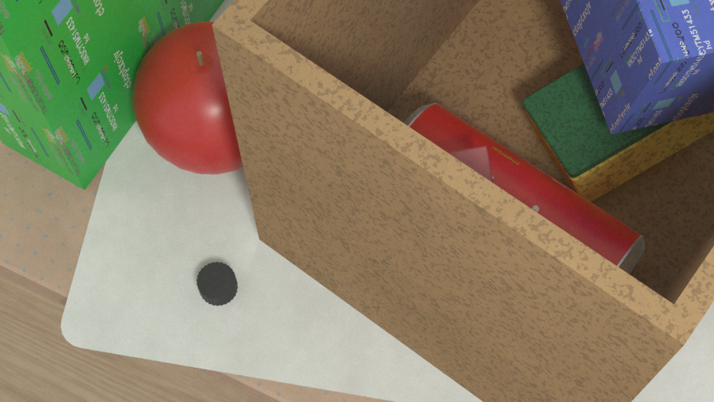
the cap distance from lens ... 610 mm
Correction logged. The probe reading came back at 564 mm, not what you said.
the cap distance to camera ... 564 mm
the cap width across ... 18 mm
